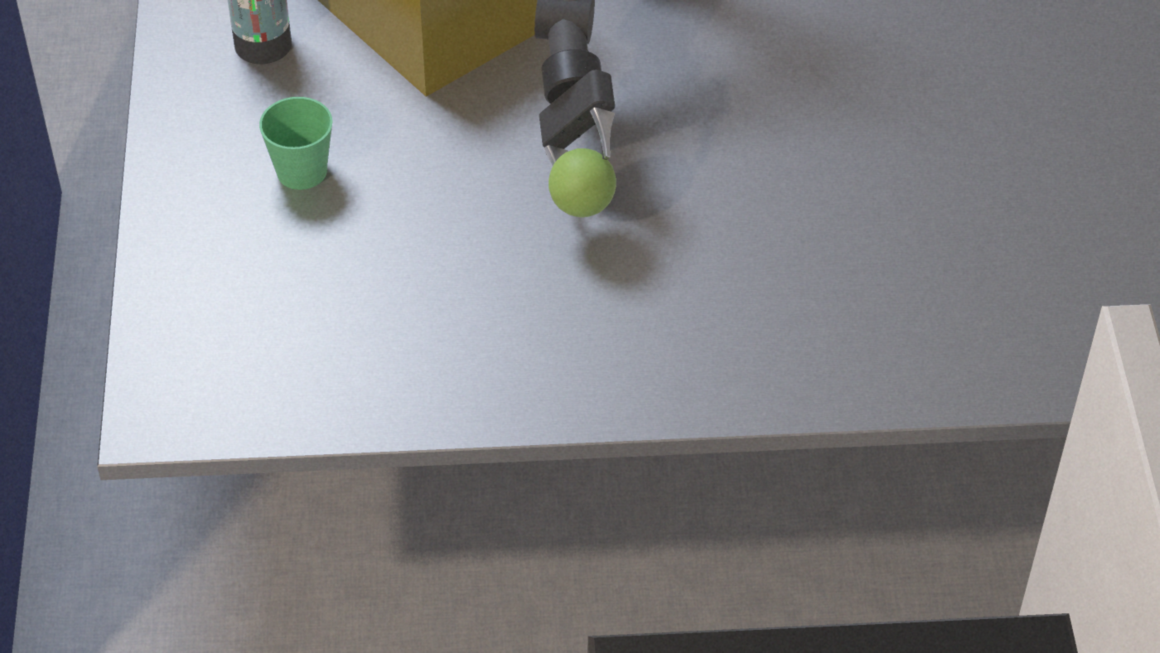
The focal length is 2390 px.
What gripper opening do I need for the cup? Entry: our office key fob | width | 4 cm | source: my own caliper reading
It measures about 8 cm.
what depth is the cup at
Approximately 301 cm.
